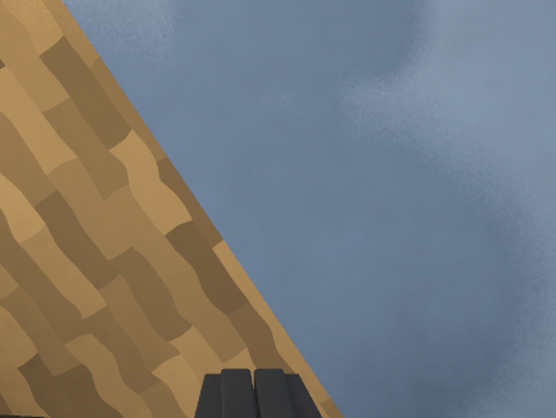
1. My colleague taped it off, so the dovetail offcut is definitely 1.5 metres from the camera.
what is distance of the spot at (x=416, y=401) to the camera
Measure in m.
0.324 metres
